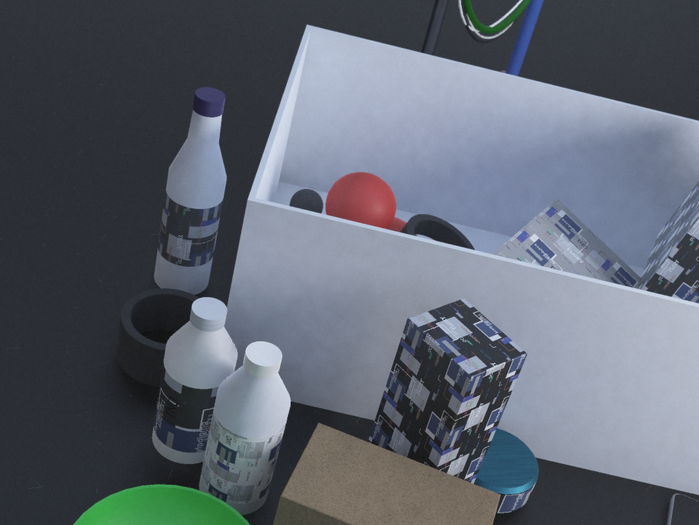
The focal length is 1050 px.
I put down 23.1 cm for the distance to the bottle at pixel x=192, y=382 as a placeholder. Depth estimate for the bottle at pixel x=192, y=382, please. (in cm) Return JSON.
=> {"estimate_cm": 89.7}
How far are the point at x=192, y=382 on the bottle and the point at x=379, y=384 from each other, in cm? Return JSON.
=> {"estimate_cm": 20.8}
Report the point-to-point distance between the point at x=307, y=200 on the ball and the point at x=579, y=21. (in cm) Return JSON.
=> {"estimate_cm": 107.9}
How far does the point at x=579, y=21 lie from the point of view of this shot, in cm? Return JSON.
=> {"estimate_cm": 209.1}
